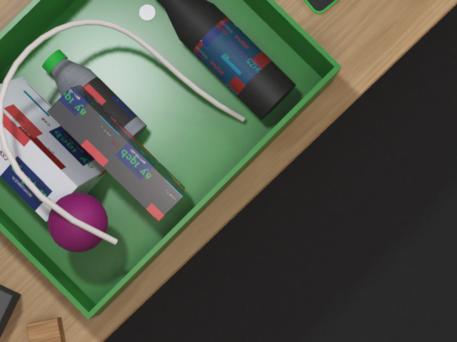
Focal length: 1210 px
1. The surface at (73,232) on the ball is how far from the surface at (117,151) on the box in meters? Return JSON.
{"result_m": 0.1}
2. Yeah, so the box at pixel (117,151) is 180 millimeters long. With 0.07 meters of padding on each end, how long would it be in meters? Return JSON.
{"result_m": 0.32}
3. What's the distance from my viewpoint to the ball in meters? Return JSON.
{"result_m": 1.38}
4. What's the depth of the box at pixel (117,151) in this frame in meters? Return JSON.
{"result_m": 1.4}
